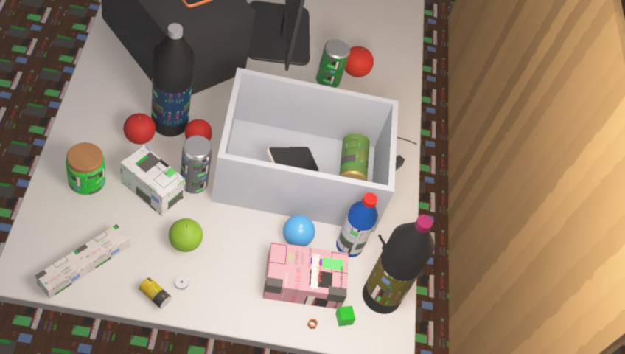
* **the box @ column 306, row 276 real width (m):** 0.12
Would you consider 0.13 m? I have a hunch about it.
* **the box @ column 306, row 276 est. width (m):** 0.12
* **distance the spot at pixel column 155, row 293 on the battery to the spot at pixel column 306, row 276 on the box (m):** 0.31
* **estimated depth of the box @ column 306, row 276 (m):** 1.6
